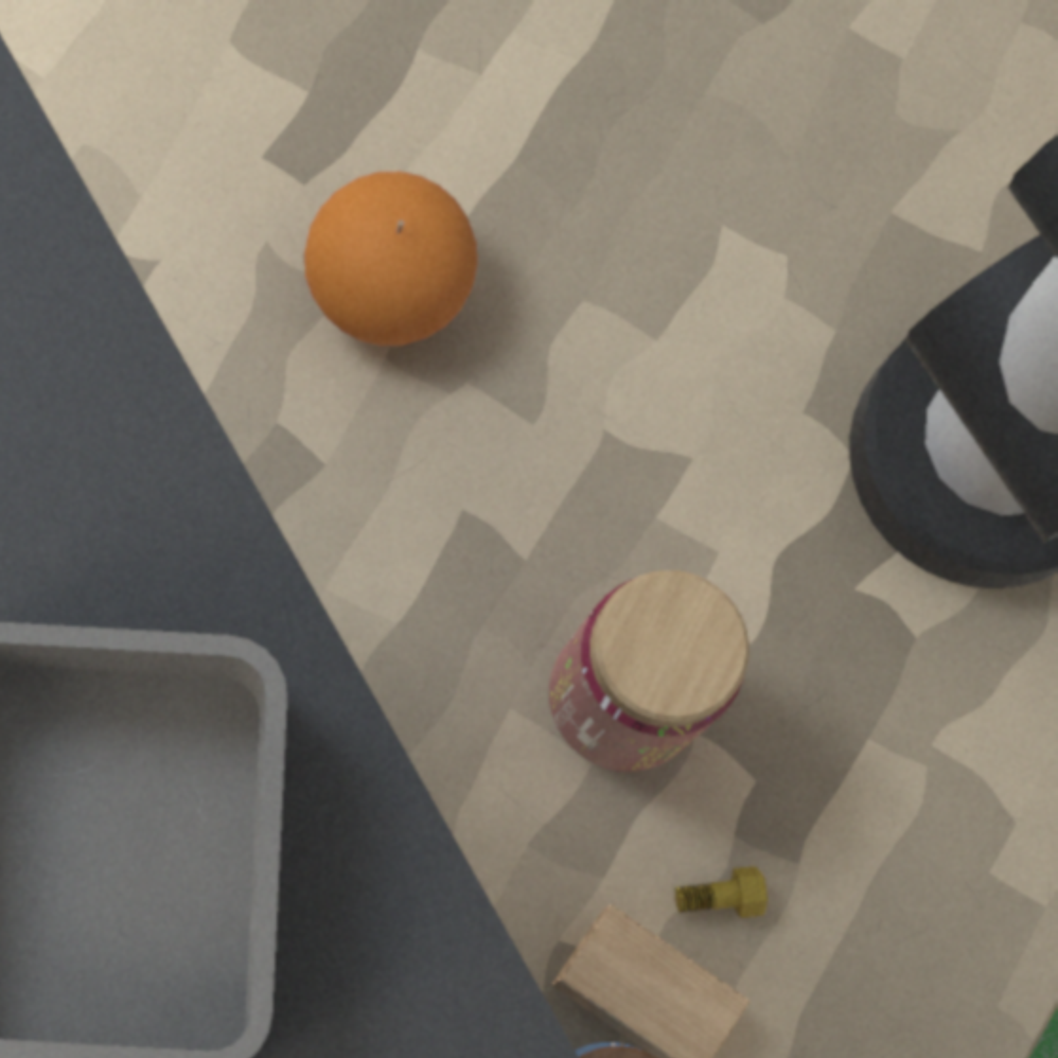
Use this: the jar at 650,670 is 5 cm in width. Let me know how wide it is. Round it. 5 cm.
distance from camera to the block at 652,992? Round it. About 95 cm.
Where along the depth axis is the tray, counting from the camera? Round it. About 54 cm.
